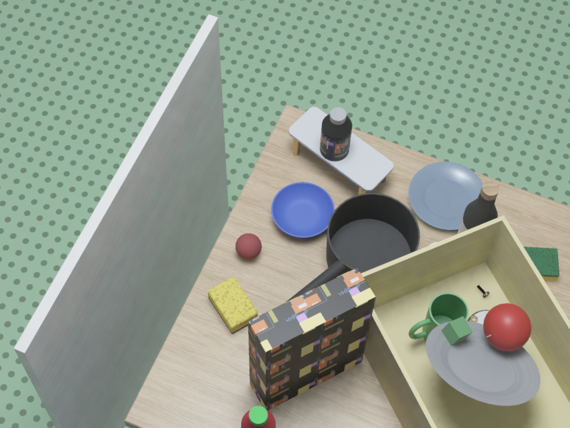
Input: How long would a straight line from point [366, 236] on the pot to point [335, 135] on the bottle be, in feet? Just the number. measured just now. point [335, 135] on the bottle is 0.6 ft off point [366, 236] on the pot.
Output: 0.6
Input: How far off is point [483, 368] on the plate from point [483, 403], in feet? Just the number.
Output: 0.4
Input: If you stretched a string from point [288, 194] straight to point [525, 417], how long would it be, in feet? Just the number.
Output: 1.7
